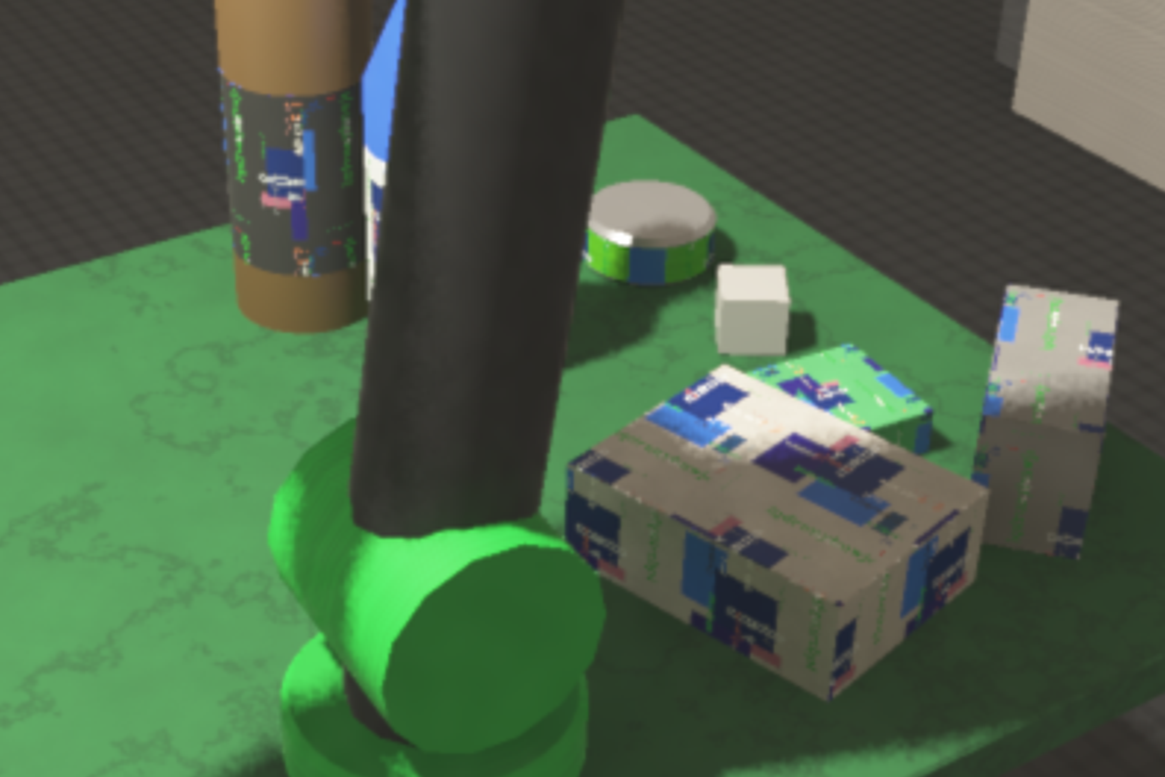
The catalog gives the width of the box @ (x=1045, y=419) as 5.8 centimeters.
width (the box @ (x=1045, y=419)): 5.8 centimeters
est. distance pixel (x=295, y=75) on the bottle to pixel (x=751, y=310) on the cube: 29.7 centimeters
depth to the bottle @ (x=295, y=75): 116.5 centimeters
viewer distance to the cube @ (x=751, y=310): 123.2 centimeters
